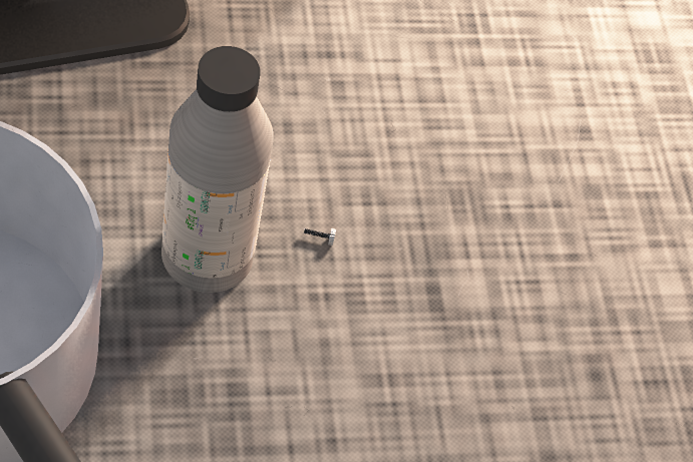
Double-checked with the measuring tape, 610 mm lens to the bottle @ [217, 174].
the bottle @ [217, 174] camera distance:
610 mm
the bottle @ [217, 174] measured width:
42 mm
